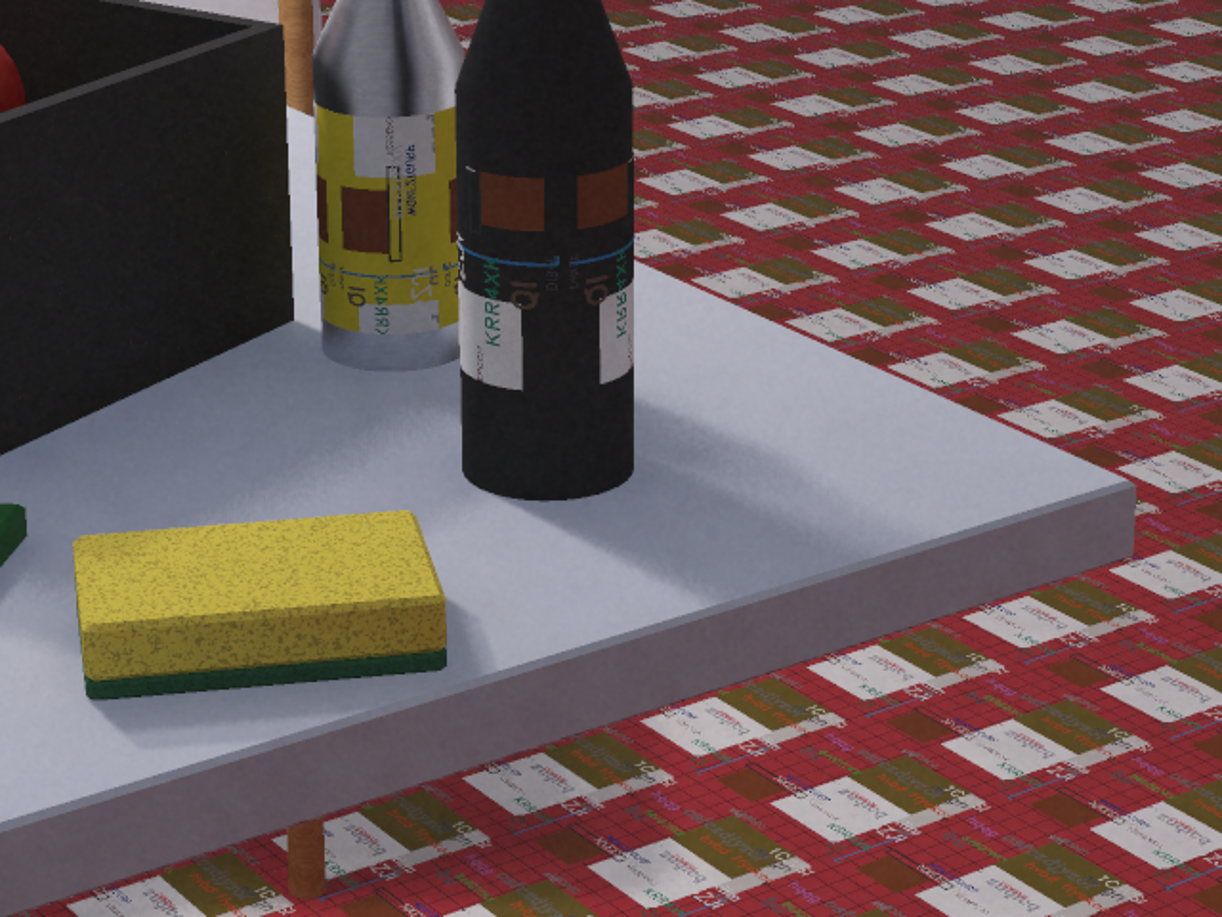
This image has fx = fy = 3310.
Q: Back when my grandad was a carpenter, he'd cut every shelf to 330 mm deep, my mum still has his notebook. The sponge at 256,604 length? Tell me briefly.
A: Roughly 108 mm at its longest.
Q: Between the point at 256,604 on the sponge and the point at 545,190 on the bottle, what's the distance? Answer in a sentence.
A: I'd say 183 mm.
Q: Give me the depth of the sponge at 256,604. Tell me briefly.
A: Maybe 992 mm.
